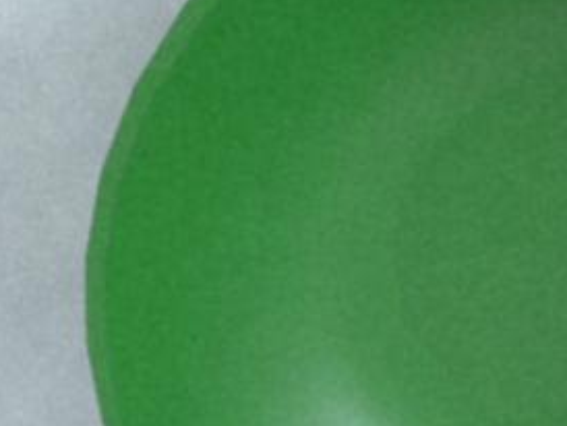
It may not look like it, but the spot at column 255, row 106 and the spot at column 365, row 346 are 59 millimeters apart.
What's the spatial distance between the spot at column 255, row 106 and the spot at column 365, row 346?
59 millimeters
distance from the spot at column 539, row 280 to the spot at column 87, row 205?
90 millimeters
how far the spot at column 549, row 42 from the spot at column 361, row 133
37 millimeters
